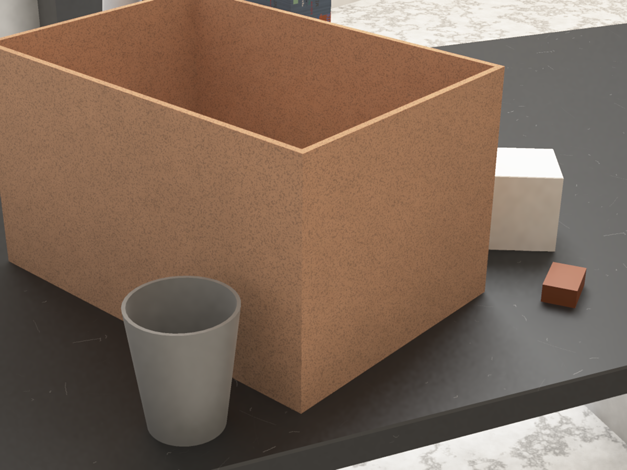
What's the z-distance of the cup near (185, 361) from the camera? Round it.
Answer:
Roughly 81 cm
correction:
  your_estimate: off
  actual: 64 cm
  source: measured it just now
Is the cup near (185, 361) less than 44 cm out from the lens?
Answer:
No
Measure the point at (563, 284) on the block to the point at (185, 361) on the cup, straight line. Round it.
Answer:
Roughly 31 cm
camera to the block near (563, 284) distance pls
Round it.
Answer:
Roughly 83 cm
